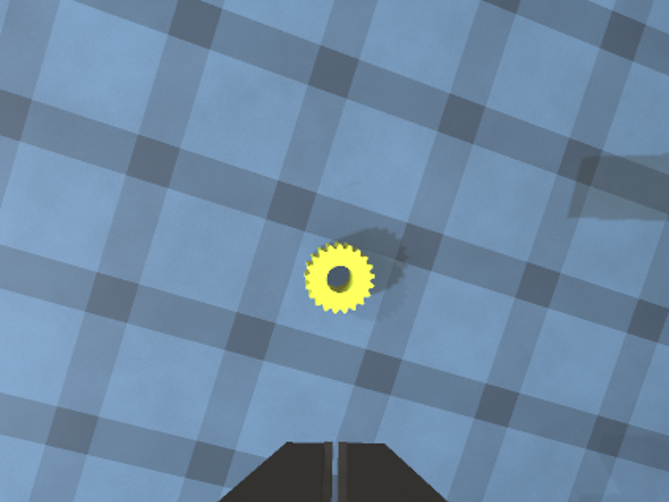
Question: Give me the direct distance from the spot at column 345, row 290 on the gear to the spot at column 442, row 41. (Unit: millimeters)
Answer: It's about 116mm.

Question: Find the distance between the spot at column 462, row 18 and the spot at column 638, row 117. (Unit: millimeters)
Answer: About 95mm.

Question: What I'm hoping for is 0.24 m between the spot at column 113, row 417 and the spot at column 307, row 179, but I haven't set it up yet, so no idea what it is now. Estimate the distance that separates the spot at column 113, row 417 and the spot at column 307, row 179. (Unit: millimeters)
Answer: About 132mm.

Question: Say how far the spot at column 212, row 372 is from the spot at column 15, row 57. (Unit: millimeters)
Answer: It comes to 150mm.

